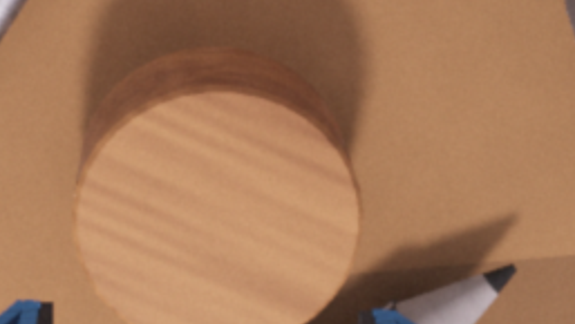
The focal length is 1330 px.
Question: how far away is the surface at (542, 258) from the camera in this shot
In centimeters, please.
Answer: 22.3

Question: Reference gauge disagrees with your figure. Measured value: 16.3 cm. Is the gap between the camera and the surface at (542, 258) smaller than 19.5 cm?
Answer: yes

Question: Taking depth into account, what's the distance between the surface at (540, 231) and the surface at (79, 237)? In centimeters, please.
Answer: 5.6

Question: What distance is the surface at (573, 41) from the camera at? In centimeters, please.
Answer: 15.3

